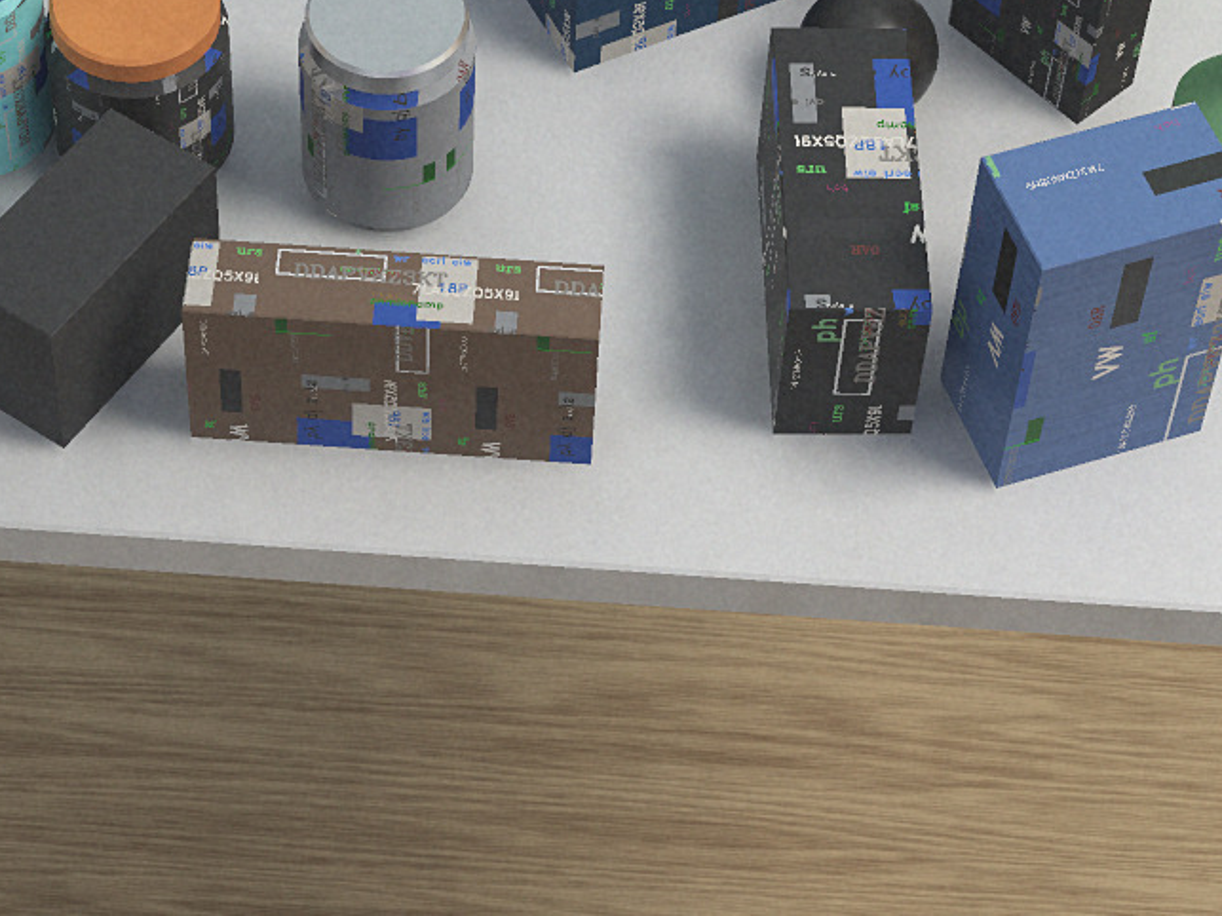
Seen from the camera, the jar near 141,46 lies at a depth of 6 feet.
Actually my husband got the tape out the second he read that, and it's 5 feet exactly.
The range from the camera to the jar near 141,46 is 5 feet.
